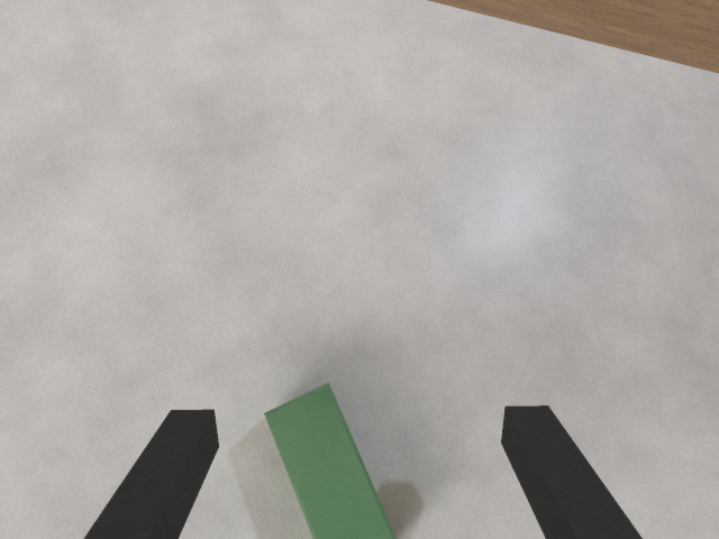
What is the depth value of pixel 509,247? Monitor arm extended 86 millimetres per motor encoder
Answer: About 181 millimetres
